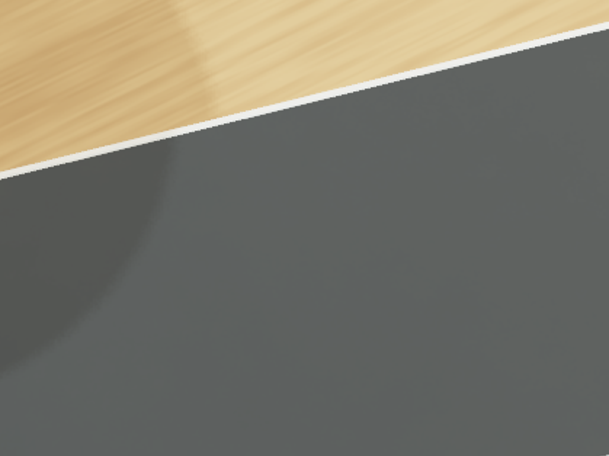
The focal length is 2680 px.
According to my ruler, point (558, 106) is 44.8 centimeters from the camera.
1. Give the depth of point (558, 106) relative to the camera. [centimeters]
44.8 centimeters.
